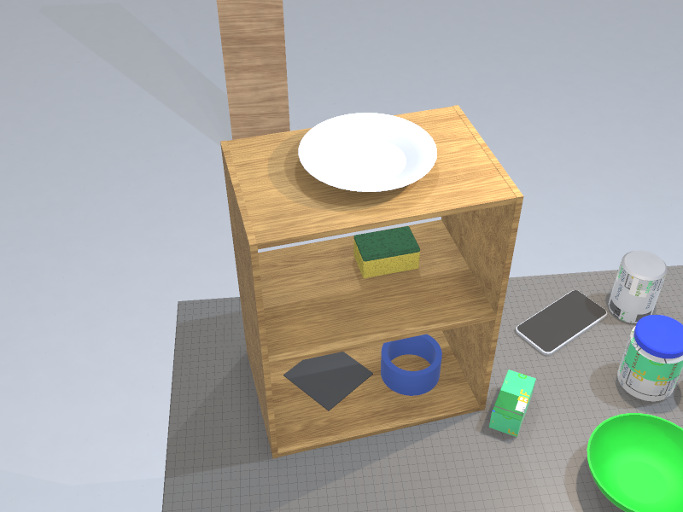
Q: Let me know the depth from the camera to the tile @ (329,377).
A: About 129.6 cm from the camera.
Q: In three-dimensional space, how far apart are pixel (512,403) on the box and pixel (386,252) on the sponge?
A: roughly 30.5 cm
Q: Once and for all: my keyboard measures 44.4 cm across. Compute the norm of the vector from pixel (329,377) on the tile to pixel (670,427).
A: They're about 51.7 cm apart.
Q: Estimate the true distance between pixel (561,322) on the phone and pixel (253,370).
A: That's roughly 53.4 cm.
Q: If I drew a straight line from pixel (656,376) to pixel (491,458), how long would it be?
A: I'd say 28.4 cm.
